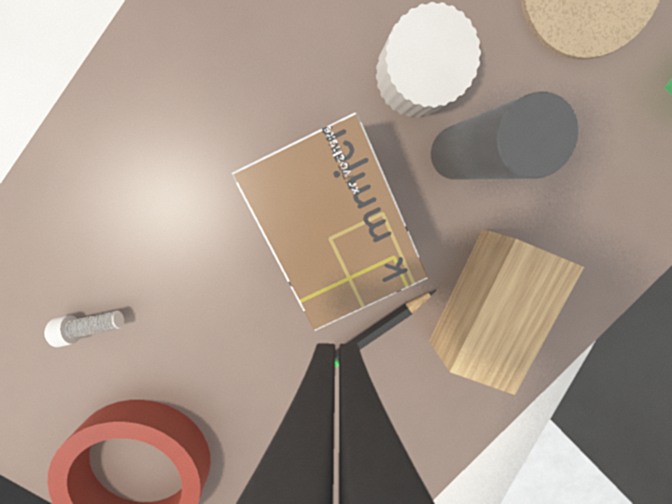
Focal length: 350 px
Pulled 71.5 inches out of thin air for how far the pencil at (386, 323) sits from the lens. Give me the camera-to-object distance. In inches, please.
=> 9.4 inches.
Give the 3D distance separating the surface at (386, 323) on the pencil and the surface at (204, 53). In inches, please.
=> 8.1 inches.
